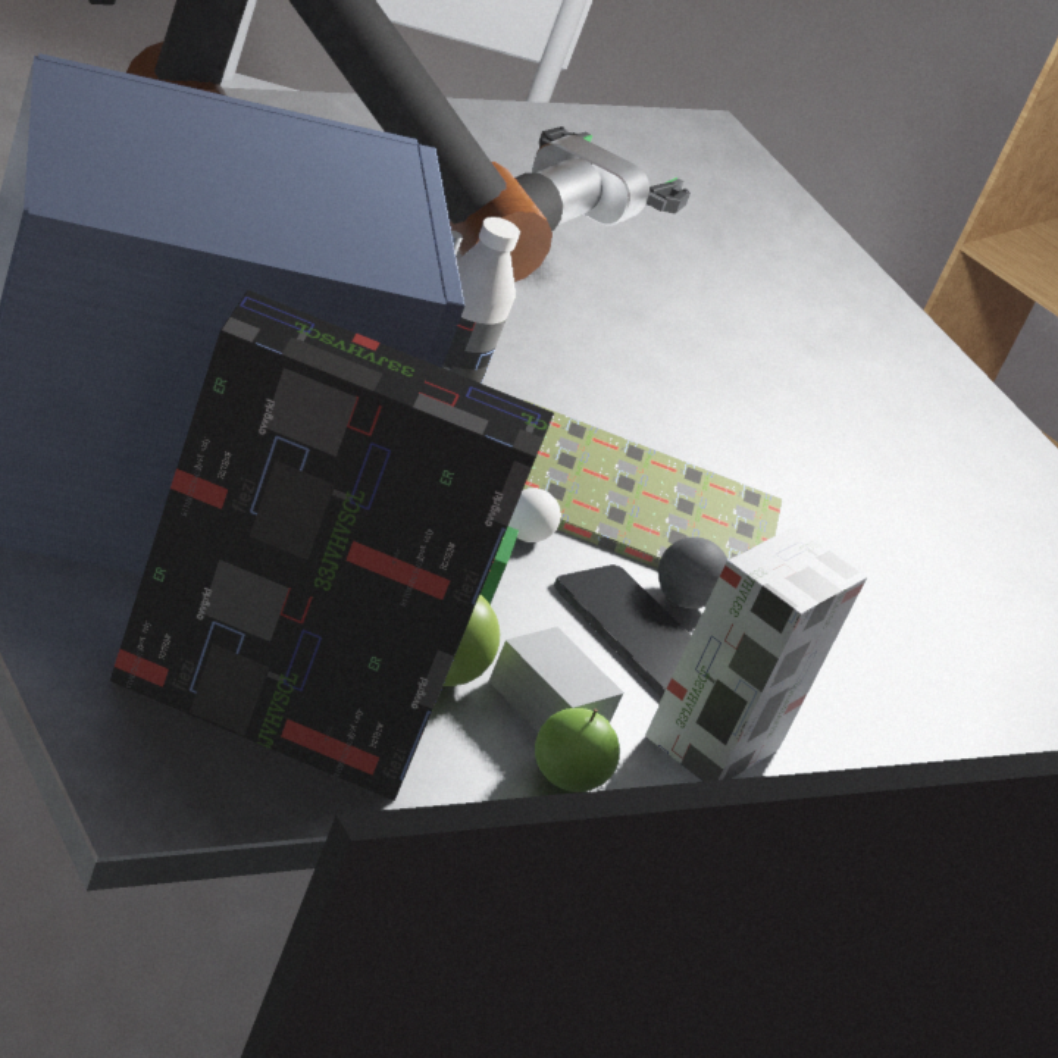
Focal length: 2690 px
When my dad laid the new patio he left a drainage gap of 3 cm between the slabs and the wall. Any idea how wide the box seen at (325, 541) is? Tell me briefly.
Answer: It's about 21 cm across.
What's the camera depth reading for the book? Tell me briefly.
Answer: 222 cm.
